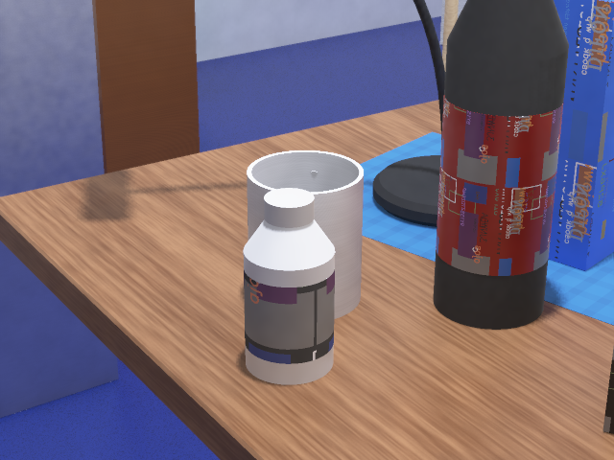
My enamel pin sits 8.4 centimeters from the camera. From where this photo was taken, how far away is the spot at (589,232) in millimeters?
880mm.

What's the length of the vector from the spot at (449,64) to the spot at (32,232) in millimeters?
370mm.

